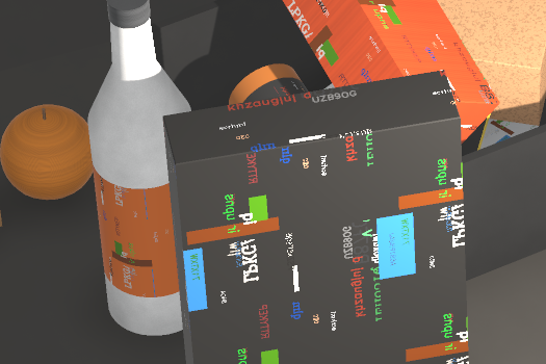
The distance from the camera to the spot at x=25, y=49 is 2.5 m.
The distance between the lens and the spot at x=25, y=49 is 2.5 m.
